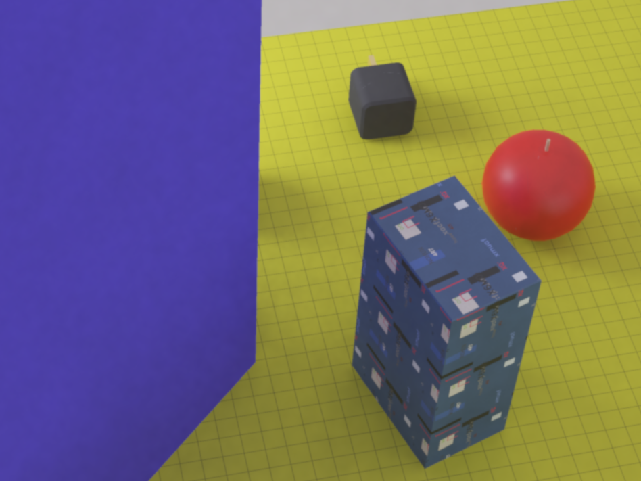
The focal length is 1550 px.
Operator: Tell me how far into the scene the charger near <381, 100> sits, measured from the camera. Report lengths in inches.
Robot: 45.8 in
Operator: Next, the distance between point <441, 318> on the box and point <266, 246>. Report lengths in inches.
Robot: 10.1 in
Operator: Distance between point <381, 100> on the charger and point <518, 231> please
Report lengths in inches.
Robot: 5.8 in
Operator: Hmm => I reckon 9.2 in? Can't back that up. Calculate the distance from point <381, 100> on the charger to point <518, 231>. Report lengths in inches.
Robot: 5.8 in
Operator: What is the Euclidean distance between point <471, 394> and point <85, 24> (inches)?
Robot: 15.8 in
